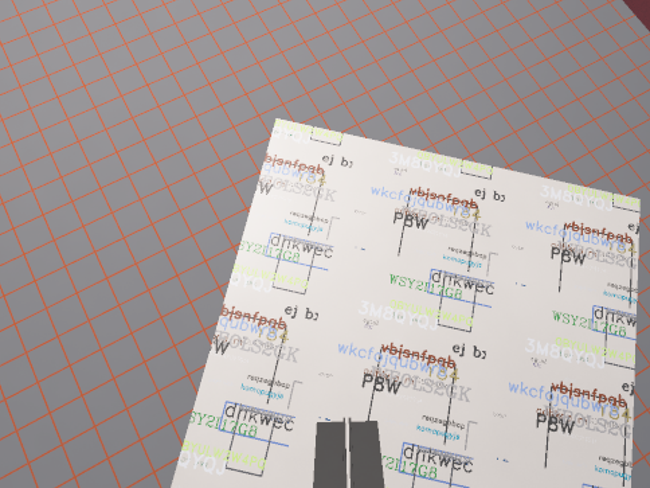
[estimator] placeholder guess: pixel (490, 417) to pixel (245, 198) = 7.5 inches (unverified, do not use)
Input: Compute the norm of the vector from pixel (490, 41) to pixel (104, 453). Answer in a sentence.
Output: The 3D distance between pixel (490, 41) and pixel (104, 453) comes to 12.2 inches.
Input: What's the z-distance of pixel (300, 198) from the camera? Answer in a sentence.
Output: In camera coordinates, pixel (300, 198) has a depth of 11.7 inches.
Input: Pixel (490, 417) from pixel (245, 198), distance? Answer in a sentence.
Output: From pixel (490, 417) to pixel (245, 198) it is 6.6 inches.
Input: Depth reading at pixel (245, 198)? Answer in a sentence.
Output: The depth of pixel (245, 198) is 11.7 inches.
